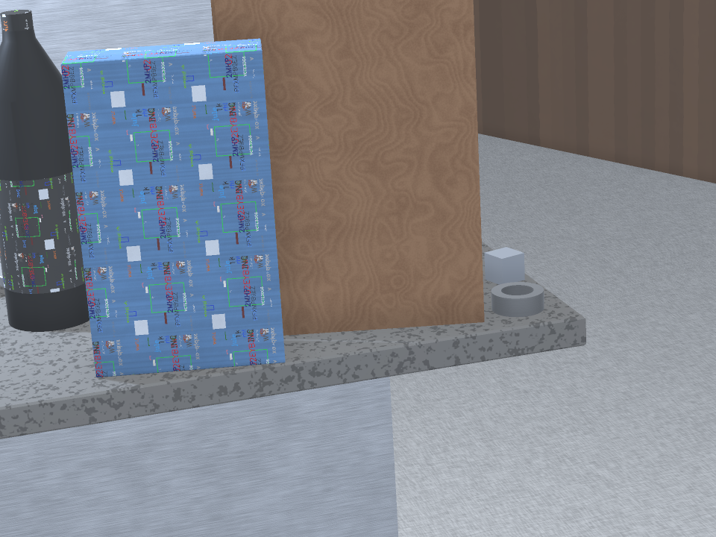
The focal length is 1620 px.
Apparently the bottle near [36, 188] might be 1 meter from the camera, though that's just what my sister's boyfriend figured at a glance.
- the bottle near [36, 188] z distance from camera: 1.6 meters
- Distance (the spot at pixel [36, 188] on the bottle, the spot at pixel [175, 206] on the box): 0.2 meters
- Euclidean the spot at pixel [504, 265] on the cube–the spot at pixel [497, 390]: 2.3 meters
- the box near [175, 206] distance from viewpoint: 1.4 meters
